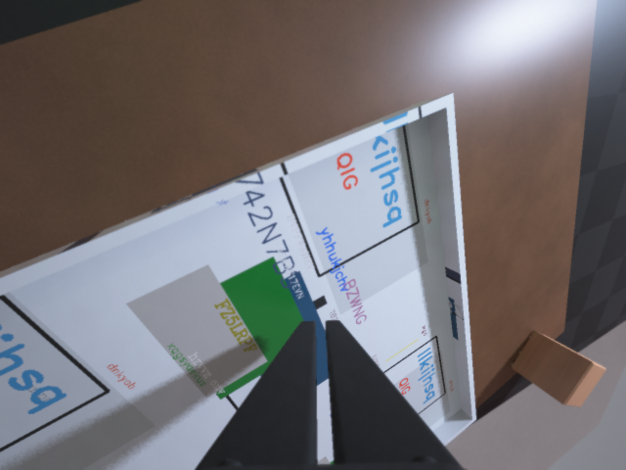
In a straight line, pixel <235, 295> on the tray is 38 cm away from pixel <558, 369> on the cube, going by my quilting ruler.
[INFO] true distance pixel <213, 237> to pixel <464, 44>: 19.4 cm
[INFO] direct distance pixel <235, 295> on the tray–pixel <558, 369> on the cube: 38 cm
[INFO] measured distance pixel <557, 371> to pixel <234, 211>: 40 cm
